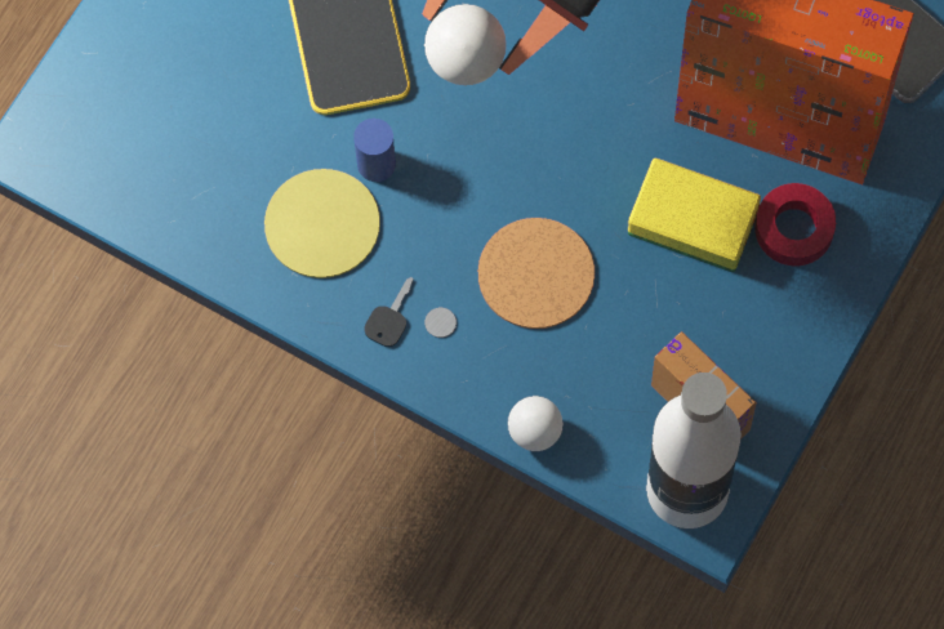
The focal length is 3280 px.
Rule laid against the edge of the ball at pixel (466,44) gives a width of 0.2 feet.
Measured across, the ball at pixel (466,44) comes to 0.2 feet.
